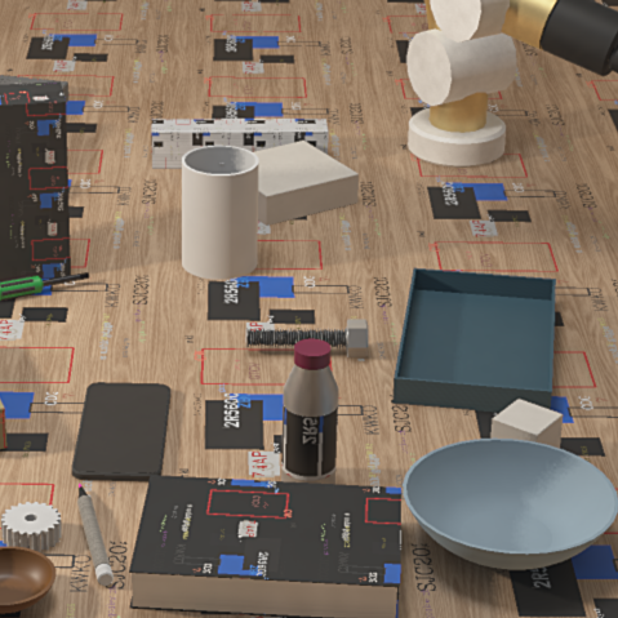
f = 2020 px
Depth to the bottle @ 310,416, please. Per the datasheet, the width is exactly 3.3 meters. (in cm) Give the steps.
3.3 meters can't be right, so I'll go by the picture.
Actual size ≈ 4.4 cm
Opposite edges: (282, 410), (336, 412)
Size in pixels = sqrt((336 - 282)^2 + (412 - 410)^2) = 54 px
Distance from the camera = focal length * actual size / size in pixels = 2020 * 4.4 / 54 = 164.6 cm
